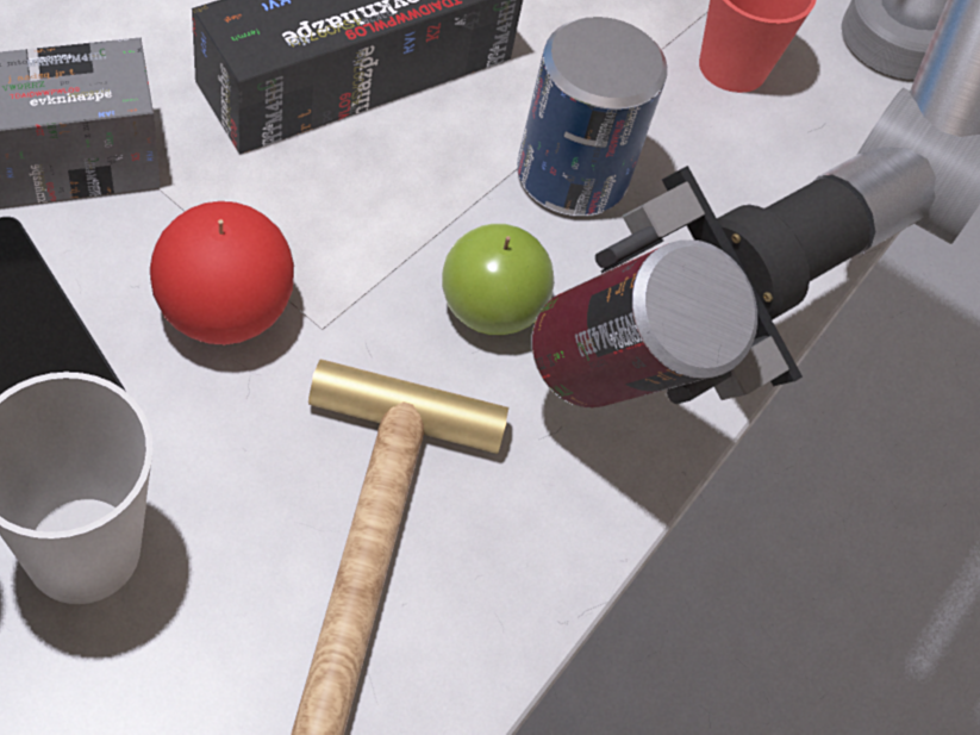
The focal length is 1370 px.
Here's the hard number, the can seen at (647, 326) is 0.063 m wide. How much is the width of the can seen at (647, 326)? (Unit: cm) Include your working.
Physical size = 6.3 cm (from the question)
There's nothing to calculate: the width is 6.3 cm.
